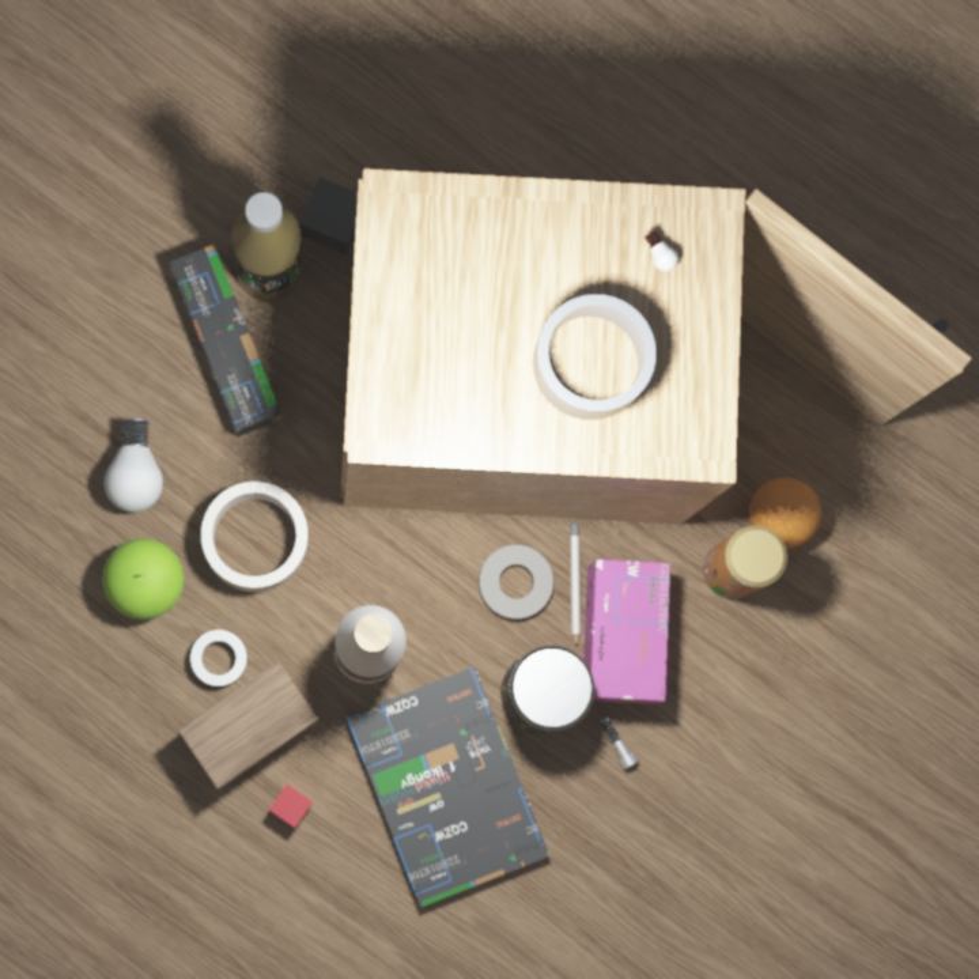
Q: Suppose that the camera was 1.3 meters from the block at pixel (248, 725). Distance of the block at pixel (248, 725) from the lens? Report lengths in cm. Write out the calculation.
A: Distance from the camera = 130.0 cm (given)
So the depth is 130.0 cm.
